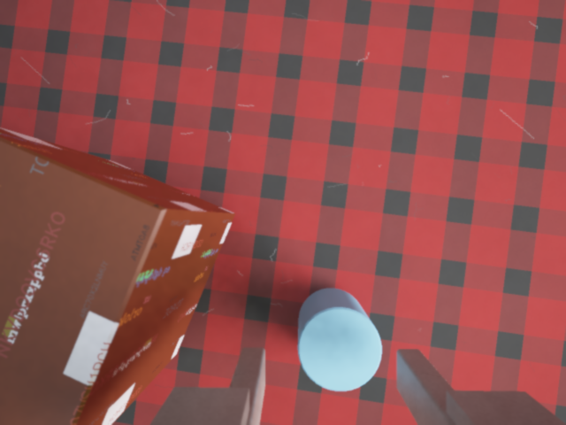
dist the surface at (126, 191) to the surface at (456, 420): 92 millimeters
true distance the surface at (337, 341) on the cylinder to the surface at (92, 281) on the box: 89 millimeters
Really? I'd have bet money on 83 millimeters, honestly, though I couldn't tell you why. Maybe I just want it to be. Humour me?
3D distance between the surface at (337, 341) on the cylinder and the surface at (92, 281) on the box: 89 millimeters
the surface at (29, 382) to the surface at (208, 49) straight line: 156 millimeters
